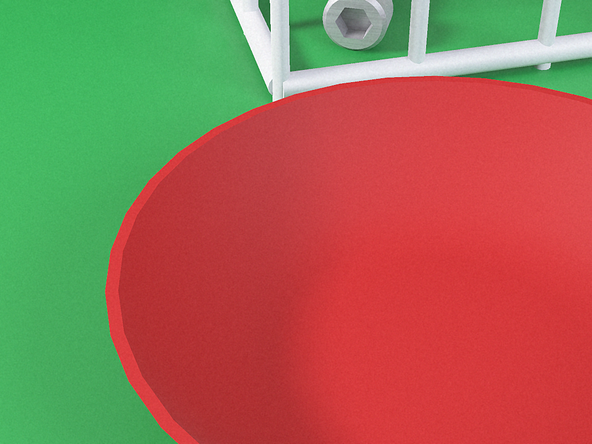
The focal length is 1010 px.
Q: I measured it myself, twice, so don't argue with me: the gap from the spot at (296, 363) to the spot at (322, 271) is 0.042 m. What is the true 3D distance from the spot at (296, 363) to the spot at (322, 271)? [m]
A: 0.042 m
